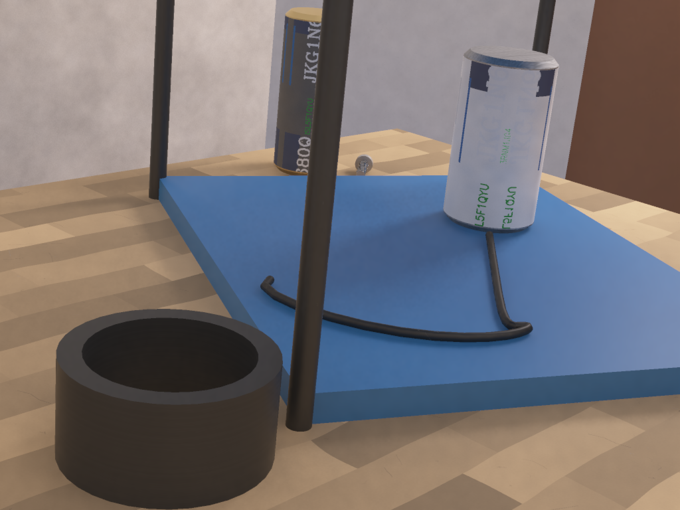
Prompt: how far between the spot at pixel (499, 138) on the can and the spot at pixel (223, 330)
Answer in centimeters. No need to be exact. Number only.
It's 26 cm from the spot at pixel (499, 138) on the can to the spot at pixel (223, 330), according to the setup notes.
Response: 26

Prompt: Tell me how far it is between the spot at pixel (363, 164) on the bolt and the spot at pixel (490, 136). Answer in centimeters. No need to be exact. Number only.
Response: 17

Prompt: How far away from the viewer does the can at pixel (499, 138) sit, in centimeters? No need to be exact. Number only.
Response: 63

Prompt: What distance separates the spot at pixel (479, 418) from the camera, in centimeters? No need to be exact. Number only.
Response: 46

